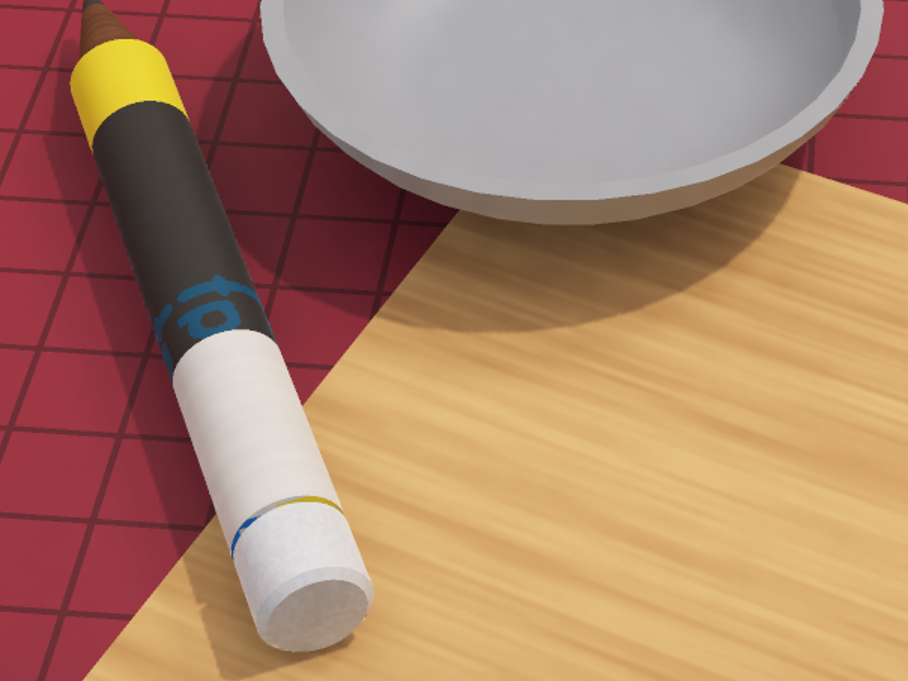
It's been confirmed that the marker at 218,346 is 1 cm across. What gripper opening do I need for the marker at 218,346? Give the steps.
True size = 1.0 cm (from the question)
There's nothing to calculate: the width is 1.0 cm.
